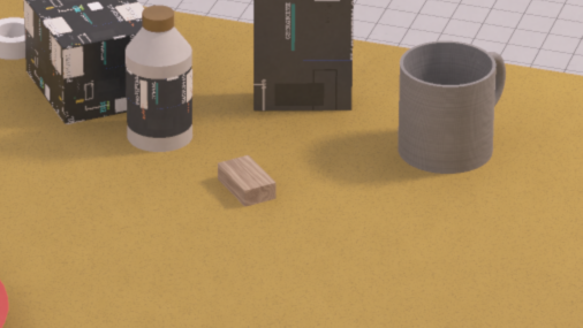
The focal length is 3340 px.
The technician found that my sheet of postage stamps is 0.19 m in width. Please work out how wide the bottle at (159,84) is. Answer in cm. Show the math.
Distance ≈ 310.8 cm
Opposite edges: (126, 78), (191, 78)
Size in pixels = 191 - 126 = 65 px
Actual size = distance · size in pixels / focal length = 310.8 · 65 / 3340 = 6.0 cm
